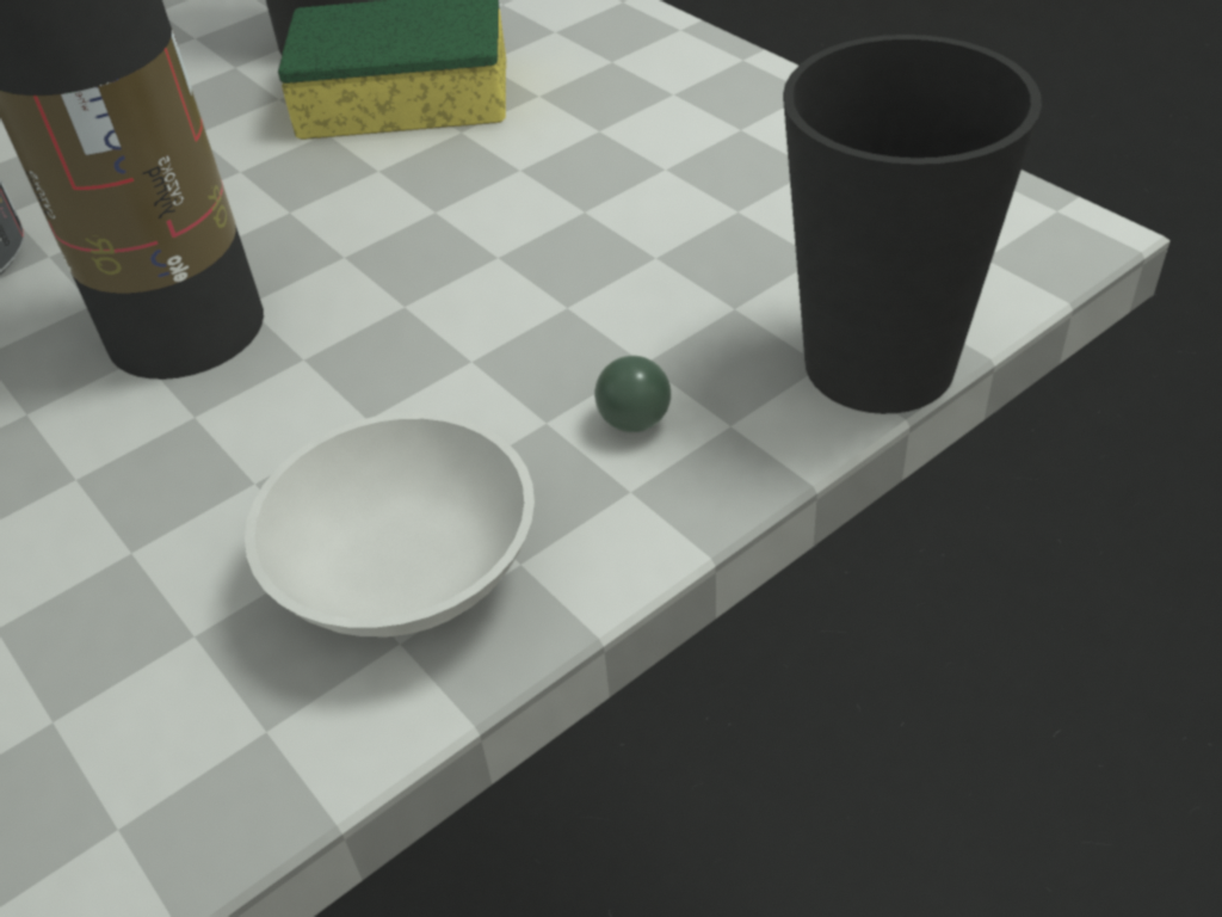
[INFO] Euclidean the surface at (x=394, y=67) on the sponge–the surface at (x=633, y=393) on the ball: 23.1 cm
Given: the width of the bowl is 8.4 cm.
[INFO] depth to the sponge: 55.2 cm
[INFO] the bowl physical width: 8.4 cm
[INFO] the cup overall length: 11.8 cm
